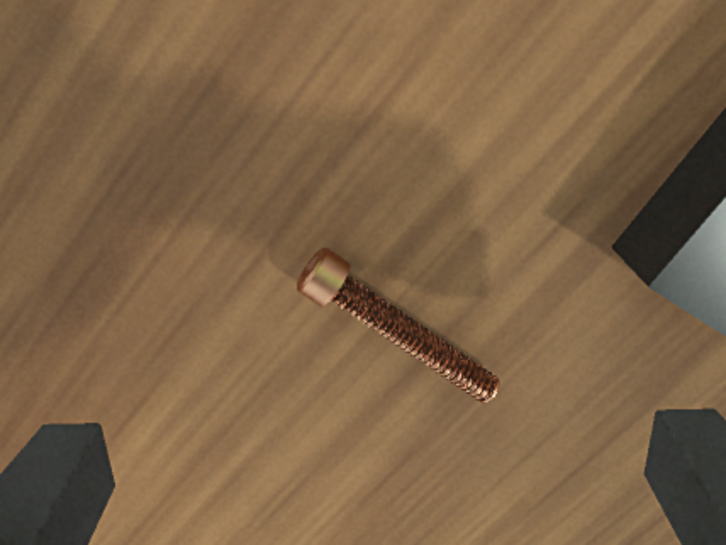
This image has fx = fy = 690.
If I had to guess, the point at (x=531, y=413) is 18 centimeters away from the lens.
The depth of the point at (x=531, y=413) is 14 centimeters.
